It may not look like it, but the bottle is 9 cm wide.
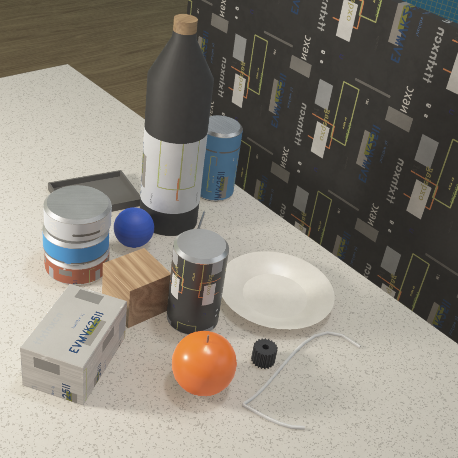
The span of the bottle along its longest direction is 33 cm.
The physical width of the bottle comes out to 9 cm.
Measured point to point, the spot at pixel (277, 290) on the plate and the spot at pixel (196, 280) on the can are 18 cm apart.
